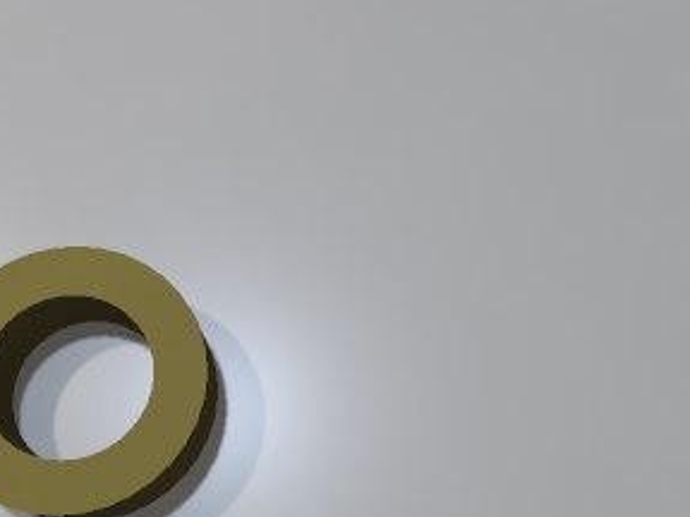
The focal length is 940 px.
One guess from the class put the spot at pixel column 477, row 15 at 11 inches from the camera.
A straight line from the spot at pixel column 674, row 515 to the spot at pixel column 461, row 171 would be 3.5 inches long.
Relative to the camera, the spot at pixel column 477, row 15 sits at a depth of 9.1 inches.
